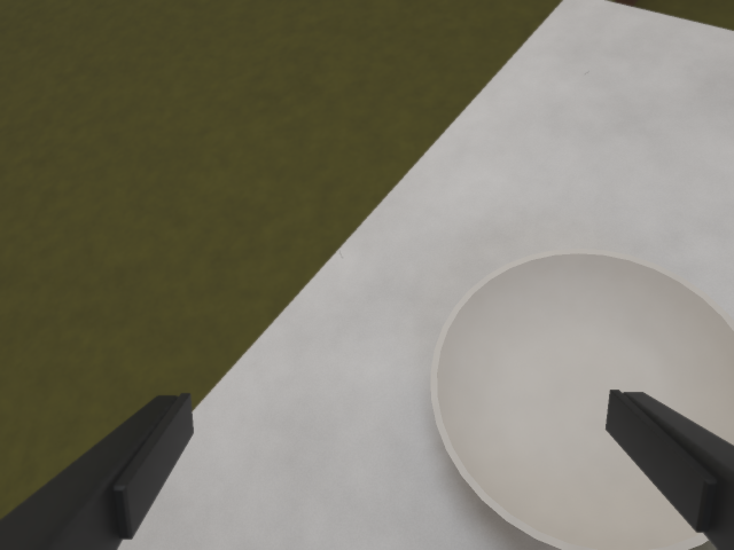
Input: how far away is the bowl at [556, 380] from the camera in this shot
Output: 25.4 centimeters
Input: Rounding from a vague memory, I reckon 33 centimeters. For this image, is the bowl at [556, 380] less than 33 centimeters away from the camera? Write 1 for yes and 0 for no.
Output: 1
